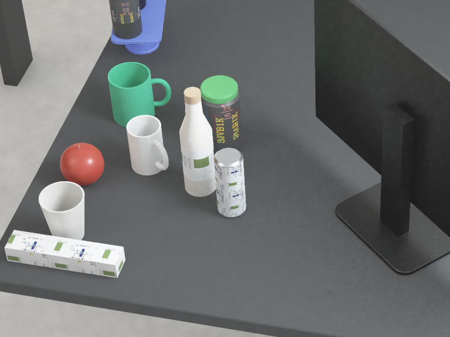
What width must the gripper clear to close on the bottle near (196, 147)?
Roughly 6 cm.
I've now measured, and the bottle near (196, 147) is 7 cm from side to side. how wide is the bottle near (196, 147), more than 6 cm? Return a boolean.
True
